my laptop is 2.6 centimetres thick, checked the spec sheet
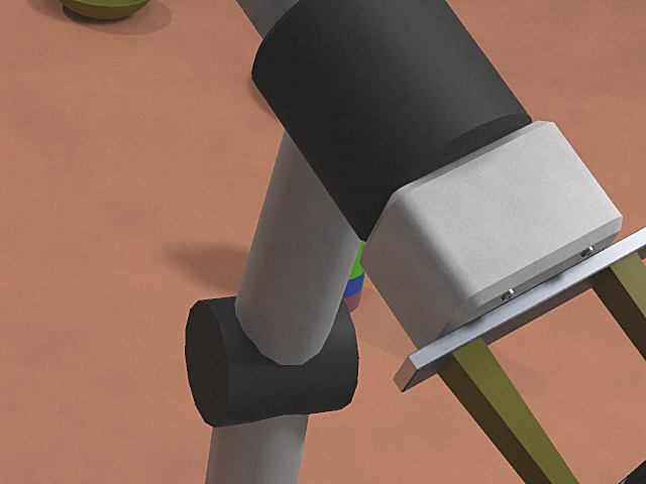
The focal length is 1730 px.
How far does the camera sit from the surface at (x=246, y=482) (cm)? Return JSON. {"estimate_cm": 89.4}
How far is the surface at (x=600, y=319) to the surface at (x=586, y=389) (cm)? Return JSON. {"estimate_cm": 9.2}
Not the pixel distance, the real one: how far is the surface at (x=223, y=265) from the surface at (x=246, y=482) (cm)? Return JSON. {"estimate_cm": 35.1}
